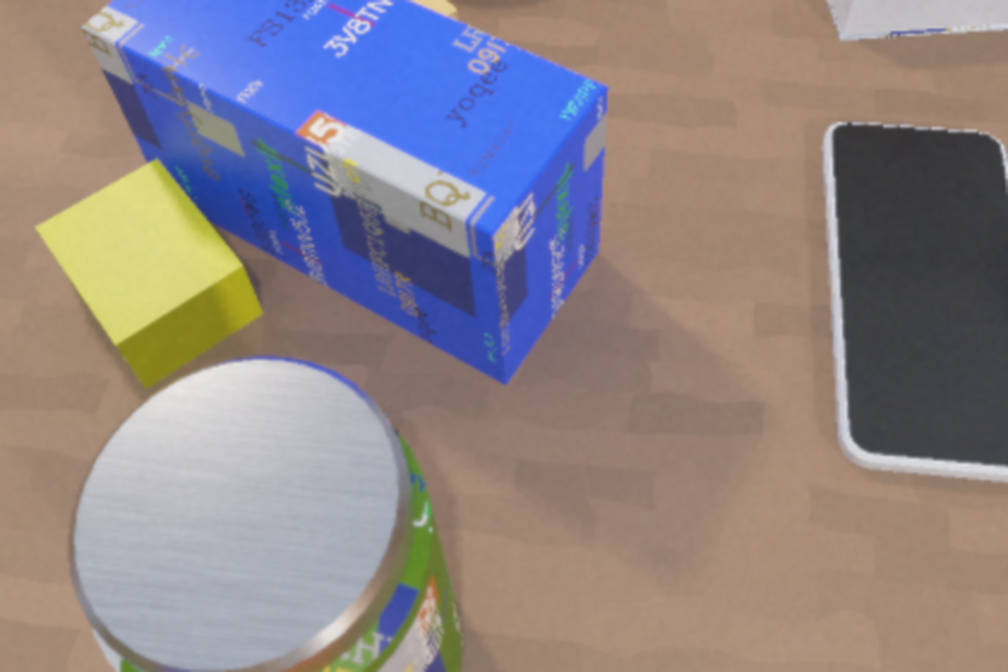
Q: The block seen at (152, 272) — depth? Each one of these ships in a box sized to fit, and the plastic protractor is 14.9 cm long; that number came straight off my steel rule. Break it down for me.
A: Real size ≈ 6.7 cm
Edge pixels: (101, 189), (207, 349)
Apparent size = √((207 - 101)² + (349 - 189)²) = 192 px
Focal length ≈ 1100 px
Distance from the camera = focal length × real size / apparent size = 1100 × 6.7 / 192 = 38.4 cm
